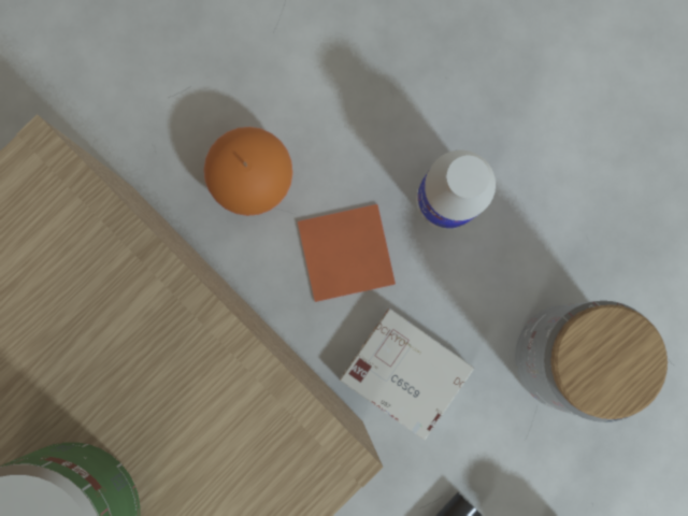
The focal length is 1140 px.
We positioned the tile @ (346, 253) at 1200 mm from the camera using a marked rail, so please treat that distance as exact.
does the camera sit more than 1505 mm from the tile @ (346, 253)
No.
